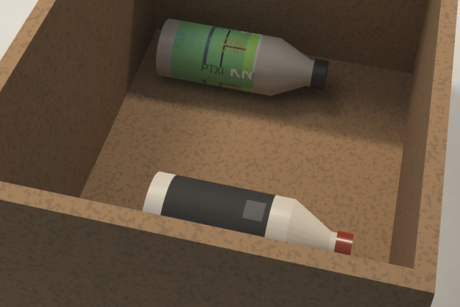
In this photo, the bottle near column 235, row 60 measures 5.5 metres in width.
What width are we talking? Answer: That 5.5 metres doesn't fit this picture. I'd estimate 0.057 metres.
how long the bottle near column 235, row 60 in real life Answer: 0.167 metres.
